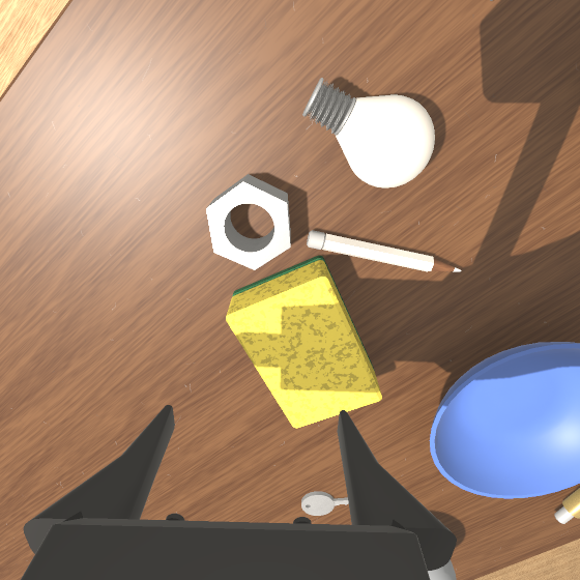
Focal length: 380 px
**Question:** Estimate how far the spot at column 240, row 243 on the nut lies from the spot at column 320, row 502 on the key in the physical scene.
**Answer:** 23 centimetres

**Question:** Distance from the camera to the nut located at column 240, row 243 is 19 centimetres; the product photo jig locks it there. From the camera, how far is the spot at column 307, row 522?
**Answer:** 10 centimetres

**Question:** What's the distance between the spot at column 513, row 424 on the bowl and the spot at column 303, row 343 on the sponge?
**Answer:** 17 centimetres

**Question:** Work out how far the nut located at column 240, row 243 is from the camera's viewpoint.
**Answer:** 19 centimetres

